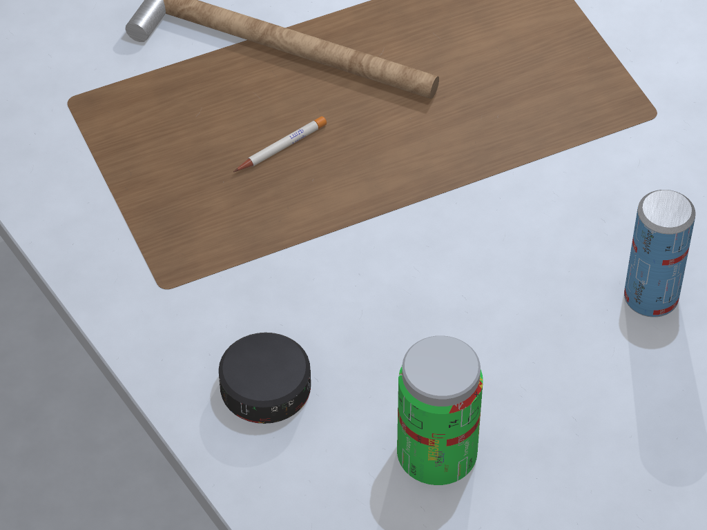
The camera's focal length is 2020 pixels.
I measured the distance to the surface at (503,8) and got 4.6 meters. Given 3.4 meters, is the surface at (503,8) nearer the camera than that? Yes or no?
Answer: No.
